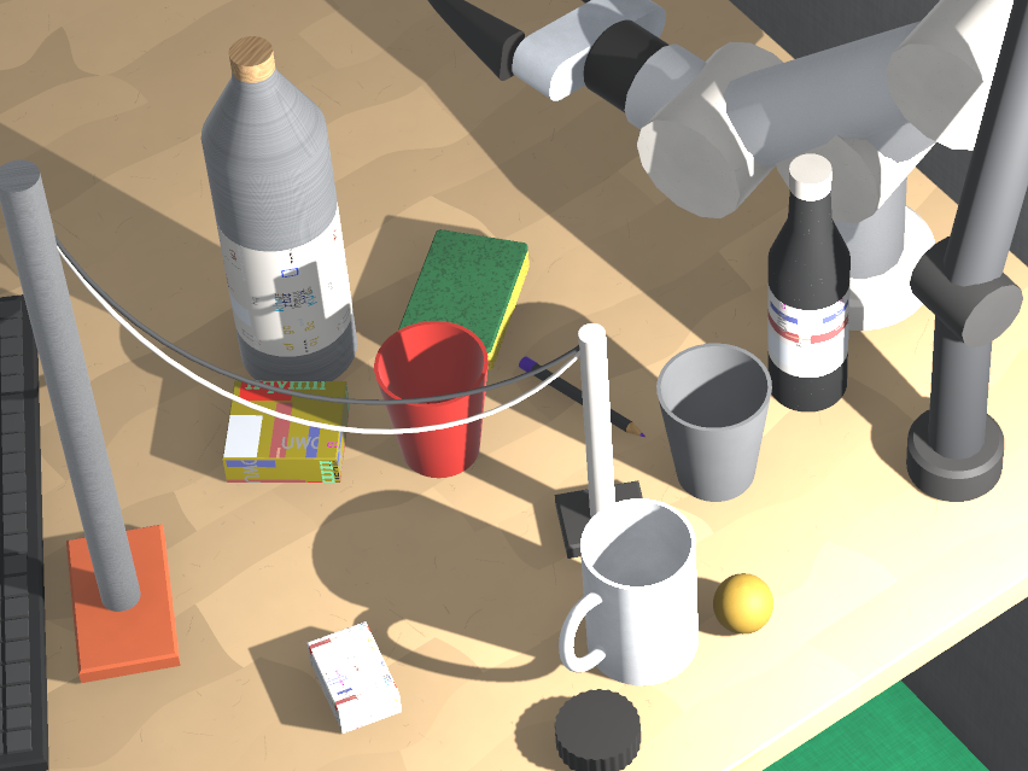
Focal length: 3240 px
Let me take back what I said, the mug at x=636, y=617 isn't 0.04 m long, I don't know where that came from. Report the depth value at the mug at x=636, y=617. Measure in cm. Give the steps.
Actual size ≈ 13.0 cm
Opposite edges: (620, 681), (659, 502)
Size in the image = √((659 − 620)² + (681 − 502)²) = 183 px
Distance from the camera = focal length × actual size ÷ size in the image = 3240 × 13.0 ÷ 183 = 230.2 cm
